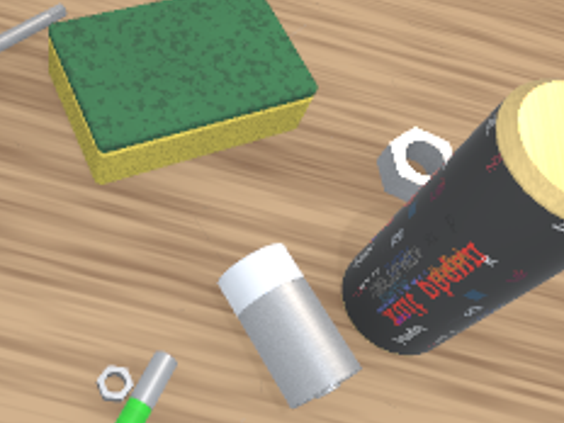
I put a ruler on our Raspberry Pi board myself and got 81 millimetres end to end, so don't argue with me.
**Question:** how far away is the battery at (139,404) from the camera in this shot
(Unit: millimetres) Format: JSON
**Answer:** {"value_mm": 264}

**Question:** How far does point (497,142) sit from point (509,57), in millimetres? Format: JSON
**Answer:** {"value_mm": 238}

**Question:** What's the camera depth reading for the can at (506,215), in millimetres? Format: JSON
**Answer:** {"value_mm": 220}

